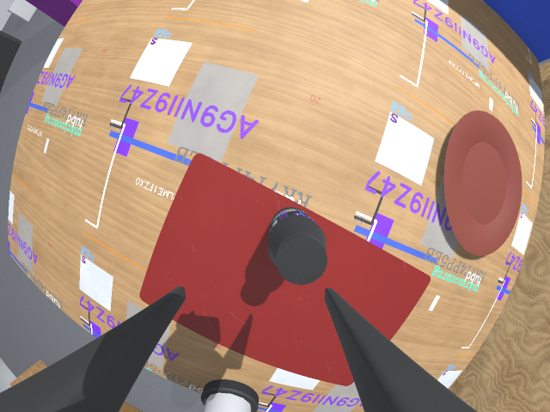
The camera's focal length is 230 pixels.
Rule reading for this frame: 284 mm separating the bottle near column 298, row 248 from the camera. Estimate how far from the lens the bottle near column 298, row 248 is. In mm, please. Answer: 284 mm.
